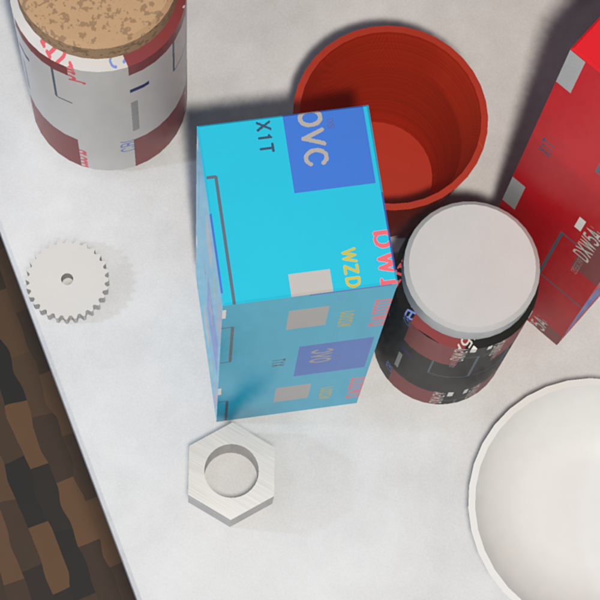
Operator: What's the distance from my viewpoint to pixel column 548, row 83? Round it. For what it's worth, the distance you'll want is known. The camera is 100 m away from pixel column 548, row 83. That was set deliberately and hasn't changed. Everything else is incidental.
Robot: That 100 m doesn't fit this picture. I'd estimate 104 centimetres.
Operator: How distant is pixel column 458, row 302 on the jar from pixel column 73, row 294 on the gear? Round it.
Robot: 21 centimetres
